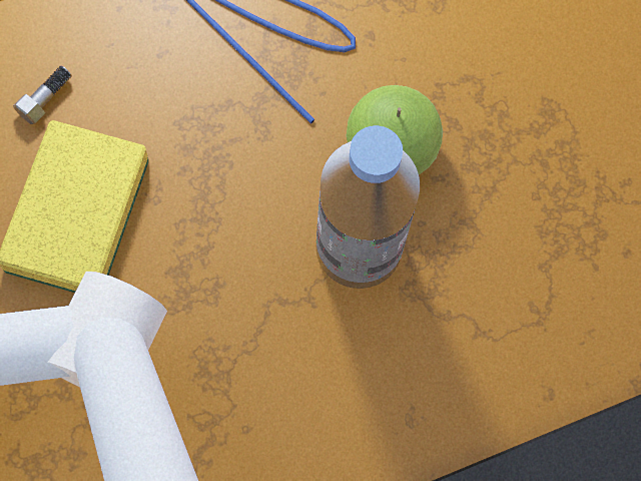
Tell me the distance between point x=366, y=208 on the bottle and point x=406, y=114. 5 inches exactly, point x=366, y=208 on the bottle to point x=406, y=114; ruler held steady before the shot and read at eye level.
5 inches
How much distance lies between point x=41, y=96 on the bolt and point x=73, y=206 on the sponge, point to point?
about 3.6 inches
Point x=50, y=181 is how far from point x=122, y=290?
about 6.3 inches
